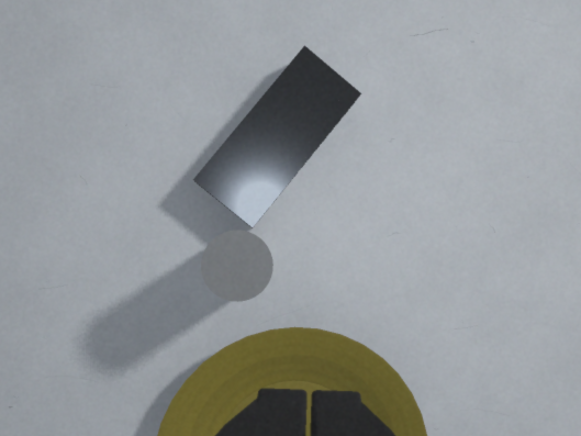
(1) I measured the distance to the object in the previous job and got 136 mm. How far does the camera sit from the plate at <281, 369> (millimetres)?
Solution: around 431 mm
